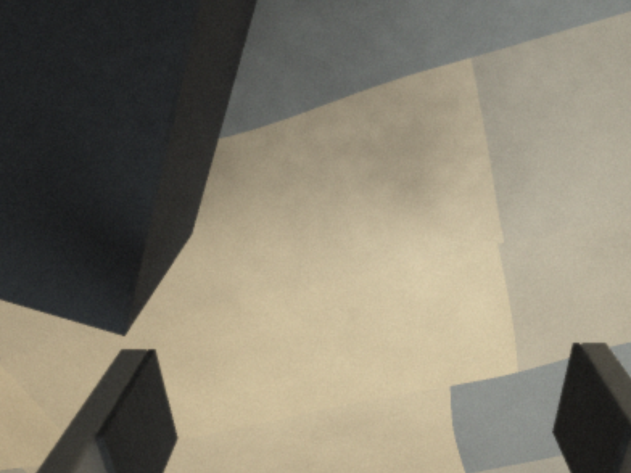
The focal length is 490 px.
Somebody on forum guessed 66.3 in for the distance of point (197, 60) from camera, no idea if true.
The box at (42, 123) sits 3.8 in from the camera.
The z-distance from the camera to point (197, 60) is 3.8 in.
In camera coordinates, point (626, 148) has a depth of 5.5 in.
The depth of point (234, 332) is 7.3 in.
